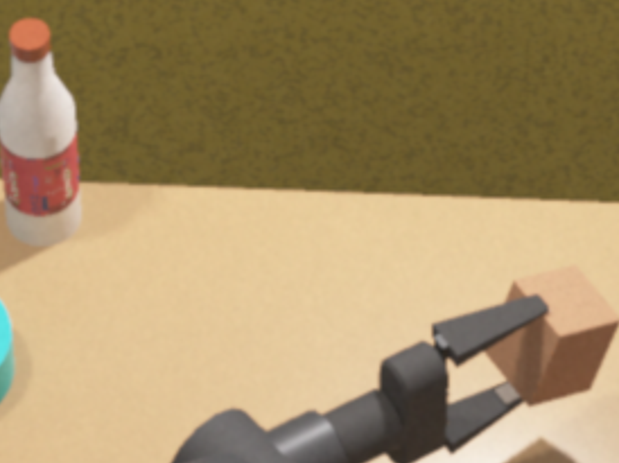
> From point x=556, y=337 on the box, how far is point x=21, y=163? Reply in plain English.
Roughly 1.5 ft.
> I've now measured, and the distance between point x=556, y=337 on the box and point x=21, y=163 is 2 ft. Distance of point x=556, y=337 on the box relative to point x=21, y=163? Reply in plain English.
Straight line: 2 ft.
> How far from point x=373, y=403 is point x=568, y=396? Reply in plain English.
0.7 ft
